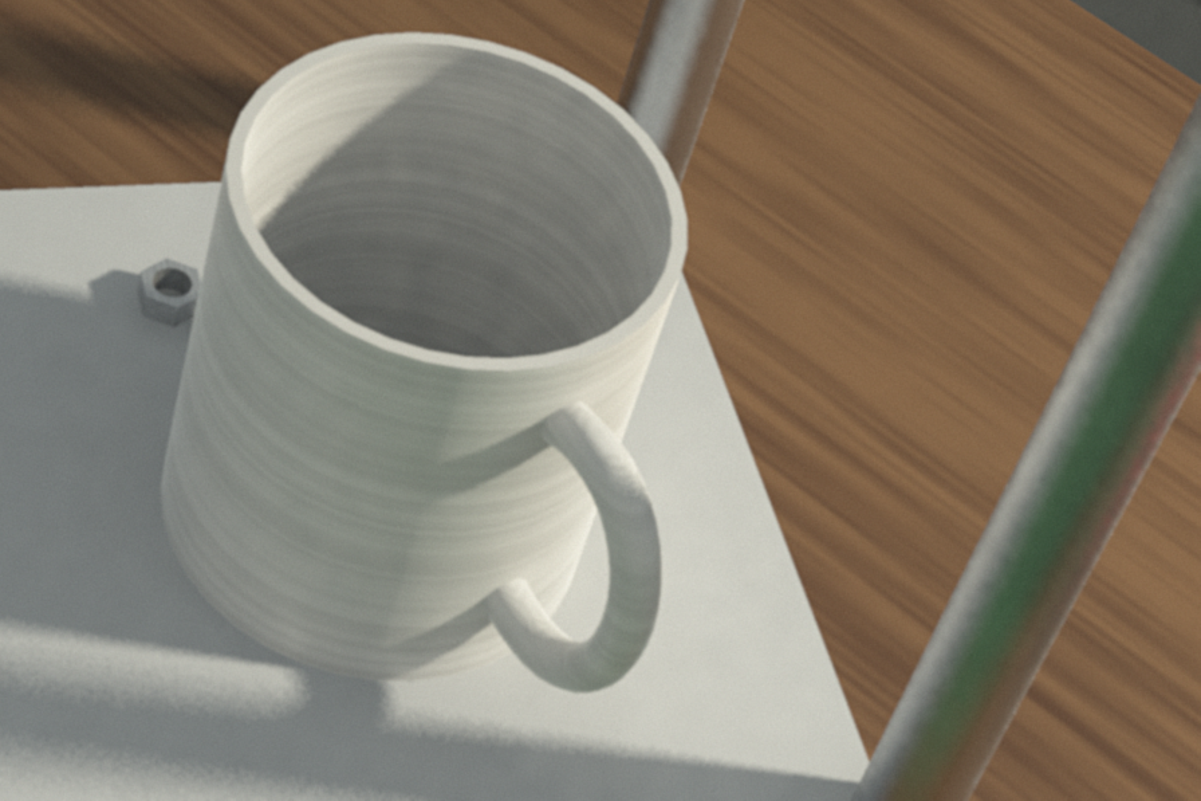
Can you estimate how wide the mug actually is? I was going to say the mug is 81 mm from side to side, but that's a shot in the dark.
About 90 mm.
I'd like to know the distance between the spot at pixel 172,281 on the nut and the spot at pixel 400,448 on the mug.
About 128 mm.
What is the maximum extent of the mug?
About 130 mm.
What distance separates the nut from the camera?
About 735 mm.
